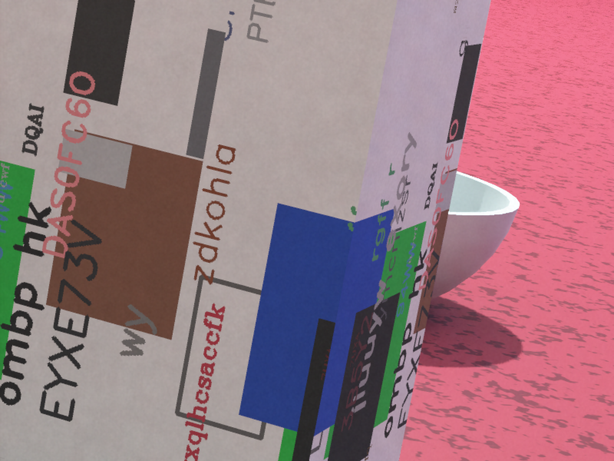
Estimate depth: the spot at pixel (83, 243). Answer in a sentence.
That's 0.39 m.
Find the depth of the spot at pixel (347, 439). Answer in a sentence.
It's 0.398 m away.
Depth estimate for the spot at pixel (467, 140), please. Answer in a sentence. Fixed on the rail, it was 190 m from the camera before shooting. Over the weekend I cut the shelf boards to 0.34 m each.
190 m can't be right. It looks like about 1.029 m.
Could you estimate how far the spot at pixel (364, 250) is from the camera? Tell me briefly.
Estimated at 0.38 m.
